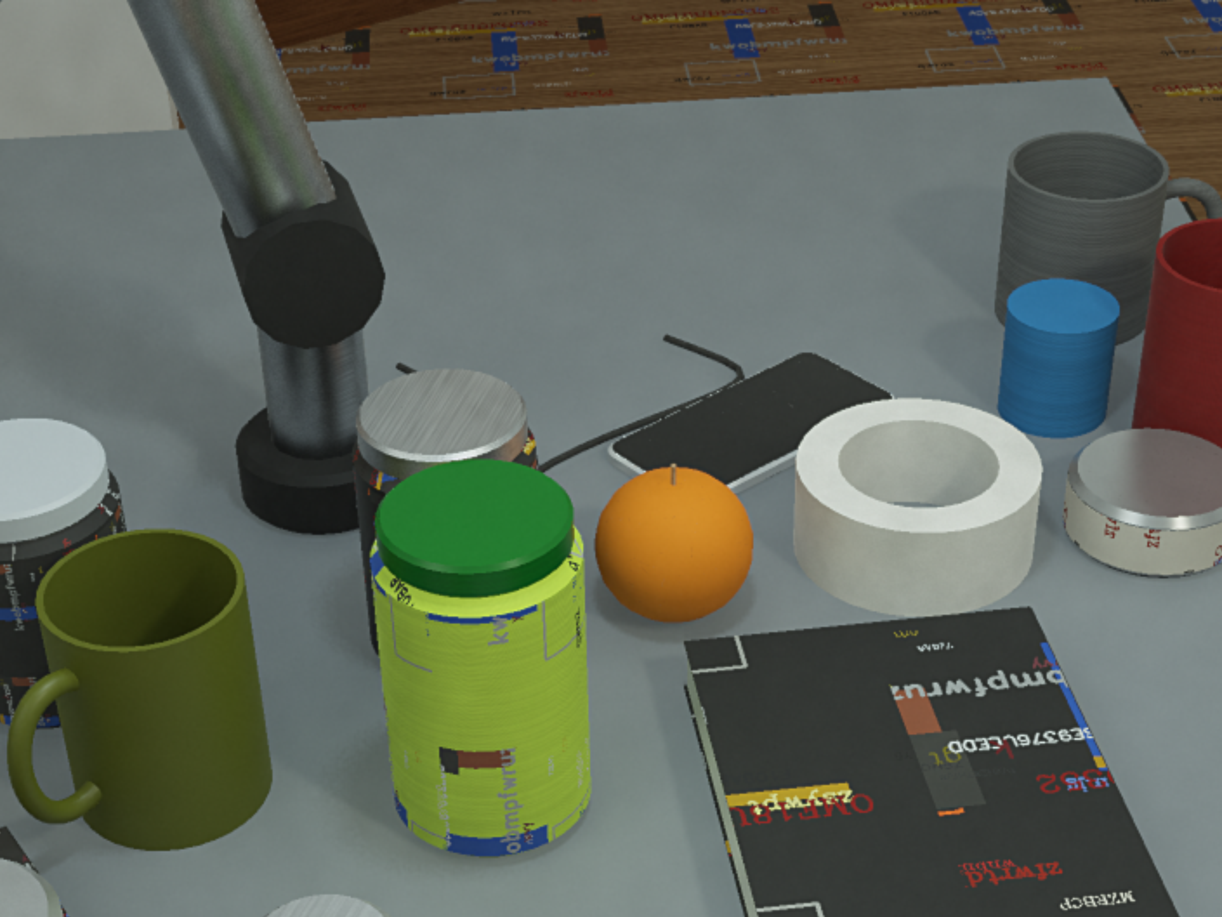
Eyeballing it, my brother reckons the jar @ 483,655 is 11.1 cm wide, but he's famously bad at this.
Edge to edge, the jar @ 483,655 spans 8.1 cm.
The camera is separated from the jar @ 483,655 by 88.8 cm.
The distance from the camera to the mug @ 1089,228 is 122.1 cm.
